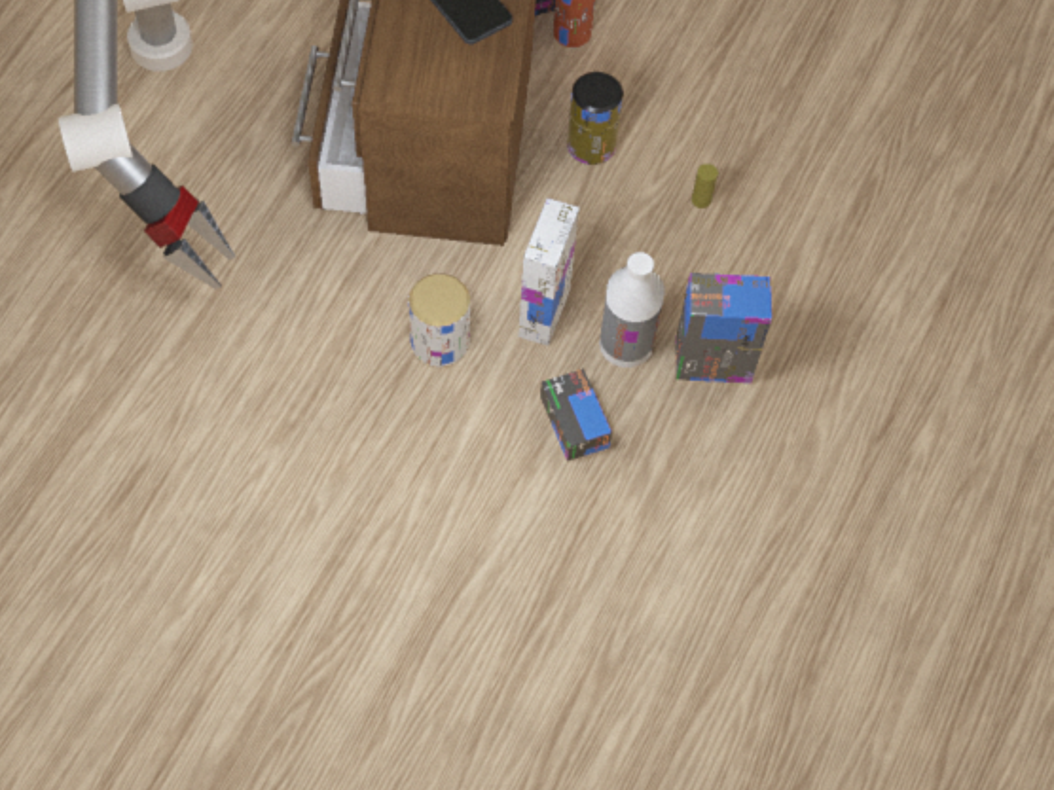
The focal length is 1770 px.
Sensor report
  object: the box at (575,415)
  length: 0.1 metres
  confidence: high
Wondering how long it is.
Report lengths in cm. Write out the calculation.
Real span ~ 10.0 cm (as stated)
There's nothing to calculate: the length is 10.0 cm.
